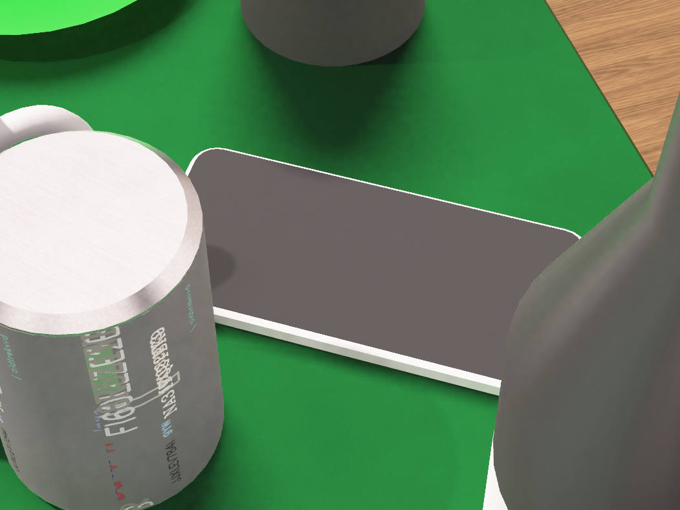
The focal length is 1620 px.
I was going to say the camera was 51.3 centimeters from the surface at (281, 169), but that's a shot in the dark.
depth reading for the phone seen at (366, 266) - 57.4 centimeters
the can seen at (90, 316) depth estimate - 43.9 centimeters
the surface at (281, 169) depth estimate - 60.2 centimeters
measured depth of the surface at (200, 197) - 59.4 centimeters
